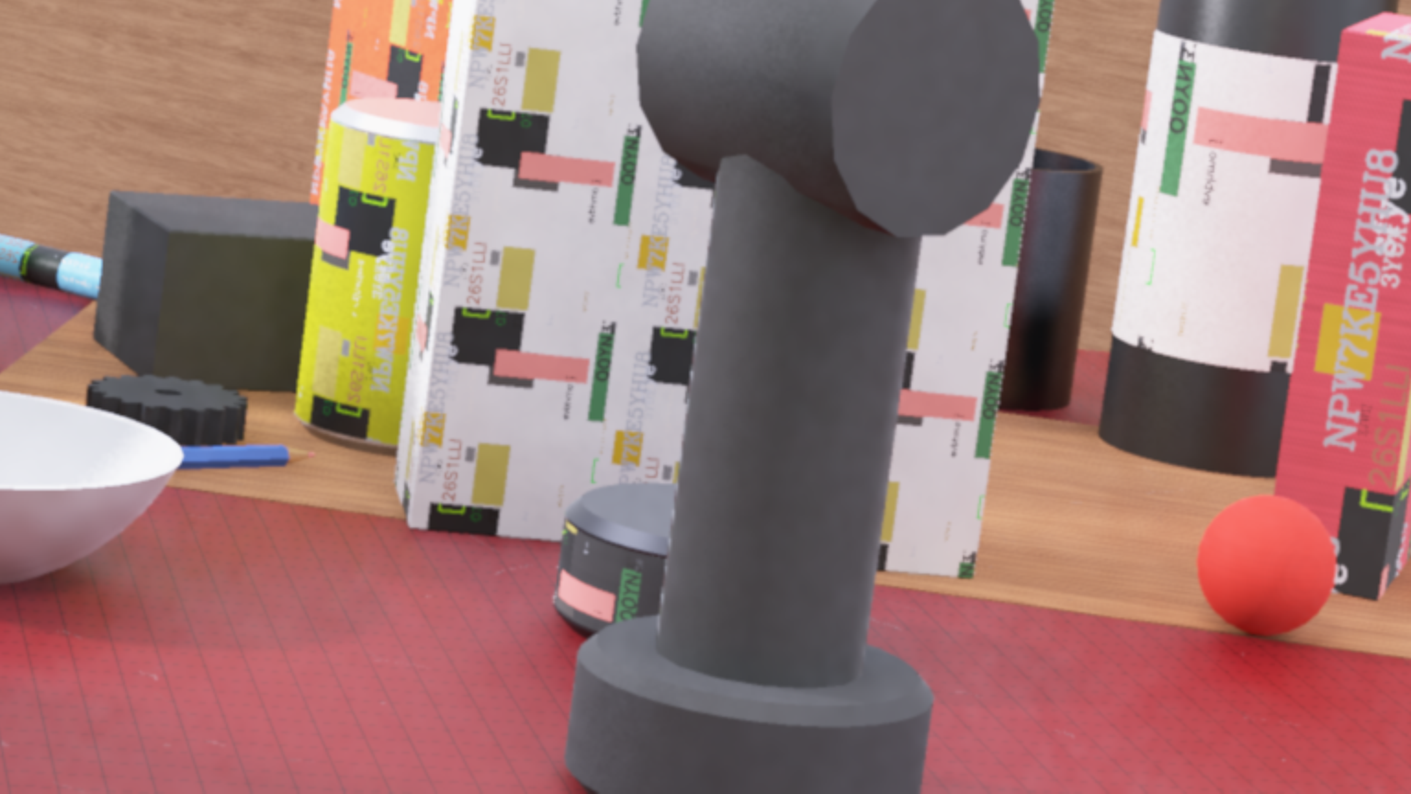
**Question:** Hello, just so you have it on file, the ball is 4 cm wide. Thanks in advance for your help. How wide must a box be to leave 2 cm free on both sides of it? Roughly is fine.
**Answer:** That comes to 8 cm.

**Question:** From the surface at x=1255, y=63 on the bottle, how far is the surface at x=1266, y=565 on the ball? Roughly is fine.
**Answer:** I get 28 cm.

